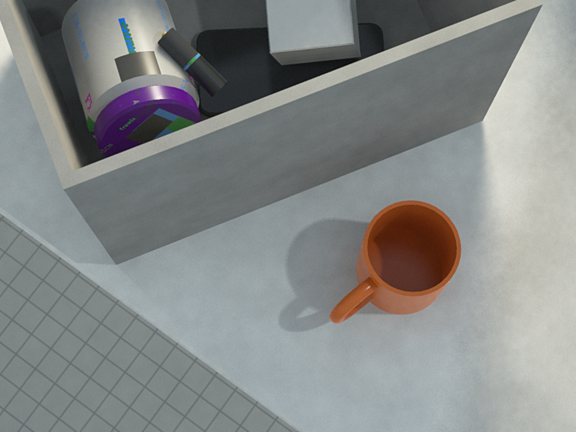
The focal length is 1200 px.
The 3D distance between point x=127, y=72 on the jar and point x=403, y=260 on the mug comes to 262 mm.
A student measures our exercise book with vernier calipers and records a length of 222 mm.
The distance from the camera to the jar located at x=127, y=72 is 757 mm.
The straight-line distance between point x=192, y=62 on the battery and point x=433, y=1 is 221 mm.
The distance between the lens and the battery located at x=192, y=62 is 769 mm.
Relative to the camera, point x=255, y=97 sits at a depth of 913 mm.
